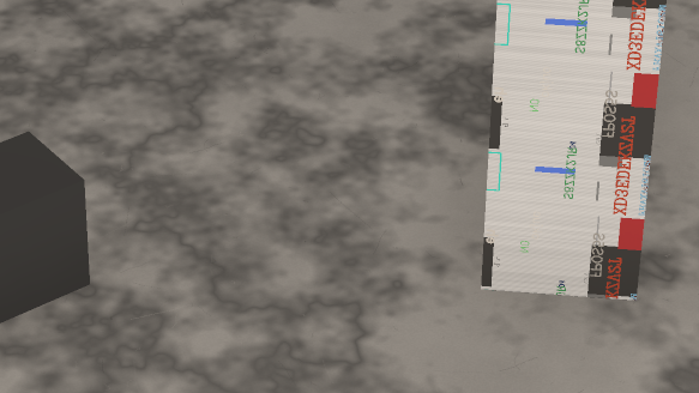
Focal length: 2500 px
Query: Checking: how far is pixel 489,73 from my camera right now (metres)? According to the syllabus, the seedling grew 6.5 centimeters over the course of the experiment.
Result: Around 1.087 metres
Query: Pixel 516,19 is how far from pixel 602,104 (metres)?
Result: Around 0.047 metres
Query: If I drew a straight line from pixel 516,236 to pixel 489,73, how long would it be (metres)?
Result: Around 0.155 metres
